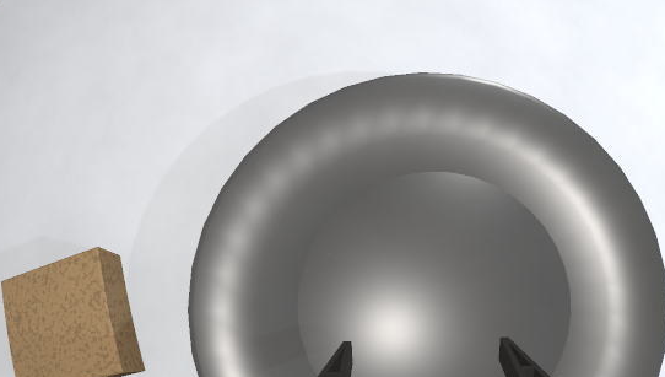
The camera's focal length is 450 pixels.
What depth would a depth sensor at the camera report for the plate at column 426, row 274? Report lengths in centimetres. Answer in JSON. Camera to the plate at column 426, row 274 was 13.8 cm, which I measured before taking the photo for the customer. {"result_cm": 13.8}
